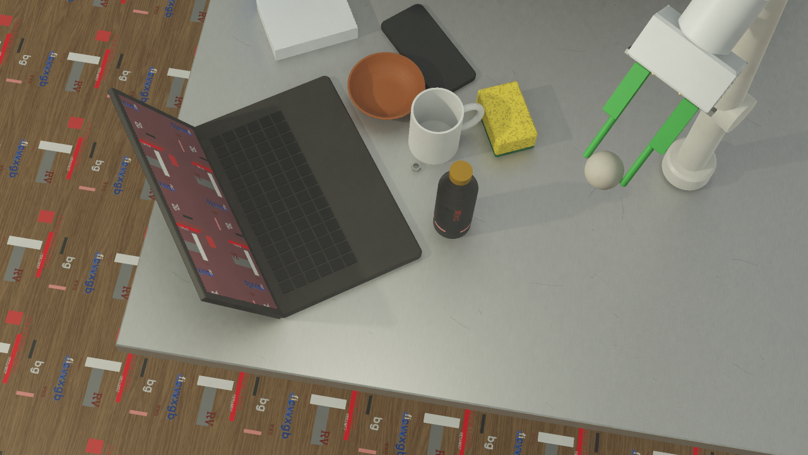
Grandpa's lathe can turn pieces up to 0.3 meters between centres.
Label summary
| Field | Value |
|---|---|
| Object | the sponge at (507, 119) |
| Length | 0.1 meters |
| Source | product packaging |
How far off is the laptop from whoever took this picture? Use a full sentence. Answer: Along the camera's viewing axis, the laptop is 1.6 meters out.
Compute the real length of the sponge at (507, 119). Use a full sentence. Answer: The overall length of the sponge at (507, 119) works out to 0.1 meters.
